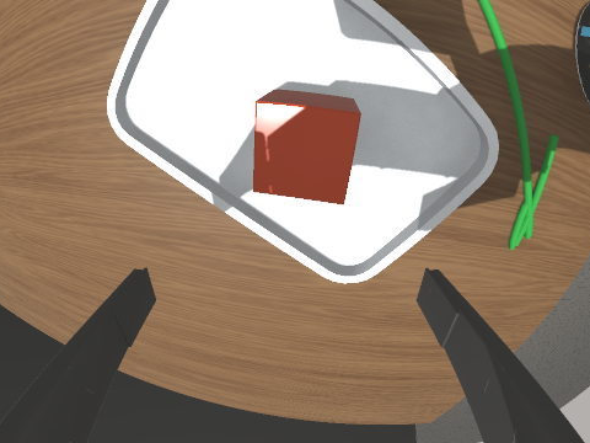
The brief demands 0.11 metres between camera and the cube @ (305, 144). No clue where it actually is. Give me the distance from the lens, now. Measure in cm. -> about 9.9 cm
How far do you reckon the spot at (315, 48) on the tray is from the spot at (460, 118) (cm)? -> about 7.7 cm
